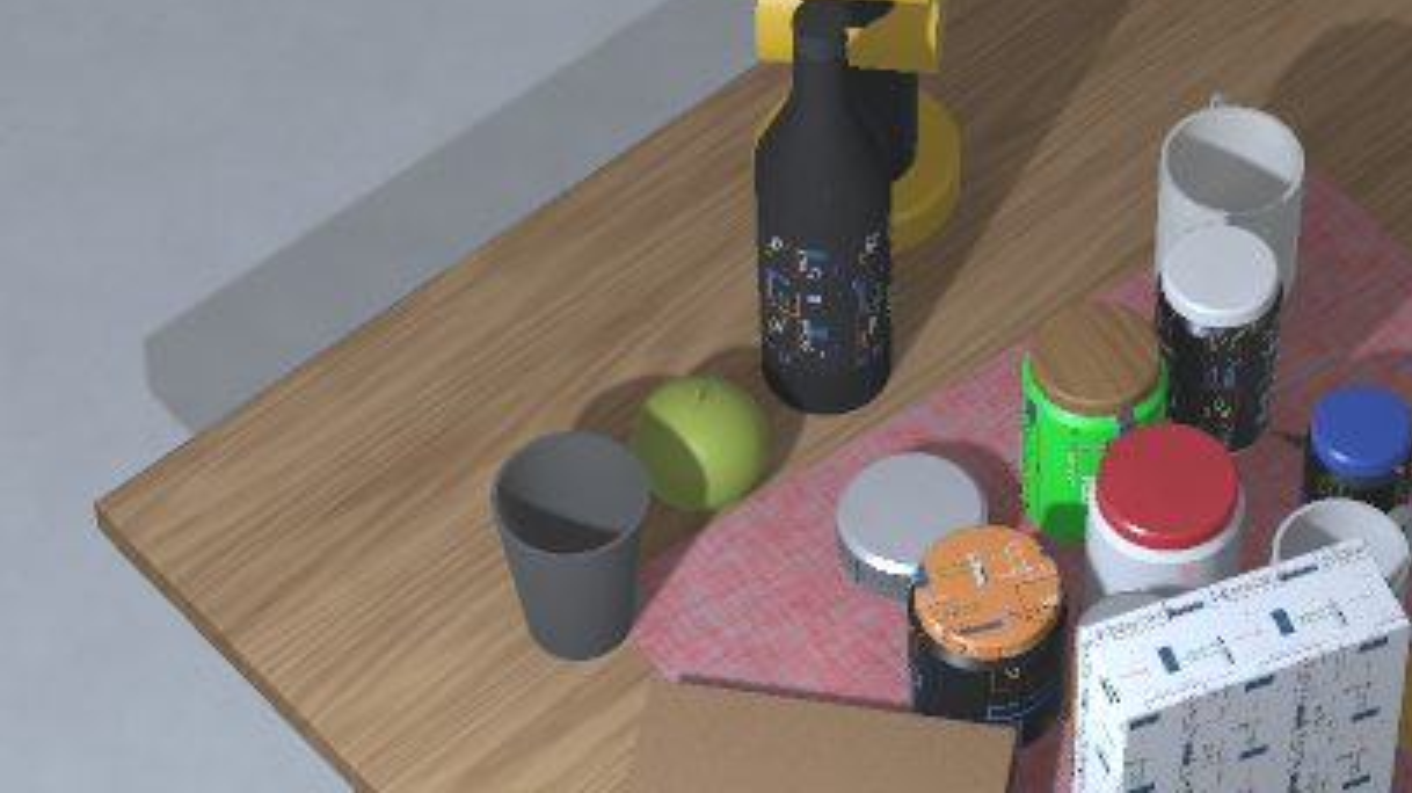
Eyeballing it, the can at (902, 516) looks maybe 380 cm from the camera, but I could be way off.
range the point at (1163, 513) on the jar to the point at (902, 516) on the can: 19 cm
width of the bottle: 7 cm
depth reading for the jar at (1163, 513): 263 cm
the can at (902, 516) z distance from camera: 275 cm
